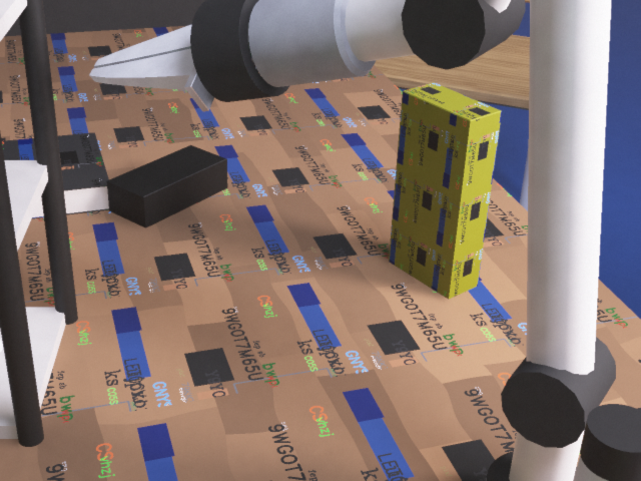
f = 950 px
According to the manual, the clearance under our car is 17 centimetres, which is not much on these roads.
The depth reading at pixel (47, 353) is 77.9 centimetres.
